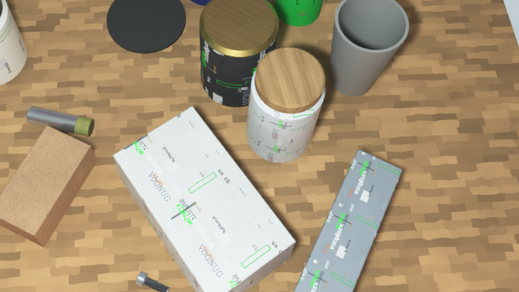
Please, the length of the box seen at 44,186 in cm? 9.7 cm end to end.
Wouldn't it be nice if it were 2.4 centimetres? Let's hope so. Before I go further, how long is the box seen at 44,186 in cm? It's about 9.7 cm long.
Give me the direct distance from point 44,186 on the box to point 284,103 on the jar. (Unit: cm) About 23.1 cm, straight-line.
